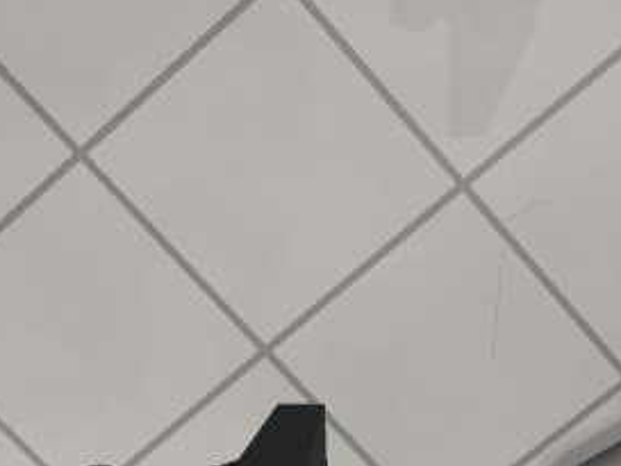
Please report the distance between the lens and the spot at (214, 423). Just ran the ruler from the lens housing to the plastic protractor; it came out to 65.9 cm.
About 21.1 cm
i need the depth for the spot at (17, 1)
About 19.8 cm
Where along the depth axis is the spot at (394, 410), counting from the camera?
About 20.5 cm
